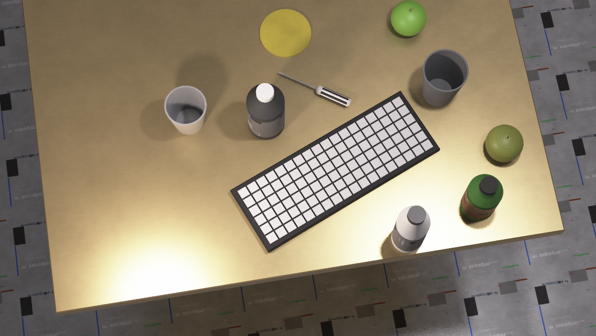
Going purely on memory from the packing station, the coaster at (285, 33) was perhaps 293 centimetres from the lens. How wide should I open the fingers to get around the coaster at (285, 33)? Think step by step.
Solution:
Distance from the camera ~ 217.9 cm
Opposite edges: (259, 33), (310, 33)
Apparent span = 310 - 259 = 51 px
Focal length ~ 1180 px
Actual span = distance from the camera * apparent span / focal length = 217.9 * 51 / 1180 = 9.4 cm
